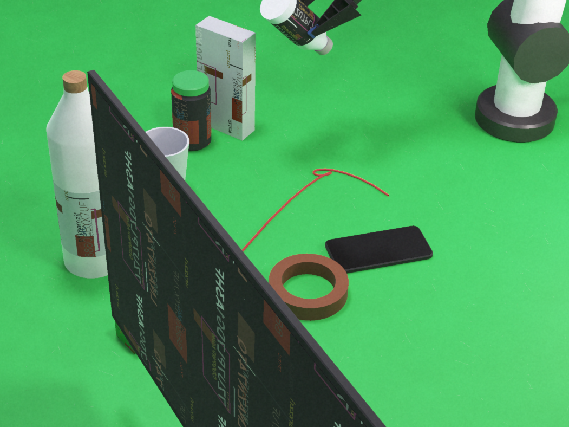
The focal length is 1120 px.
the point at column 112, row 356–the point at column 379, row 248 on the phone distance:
0.43 m
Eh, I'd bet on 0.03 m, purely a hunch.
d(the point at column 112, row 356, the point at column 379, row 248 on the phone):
0.43 m
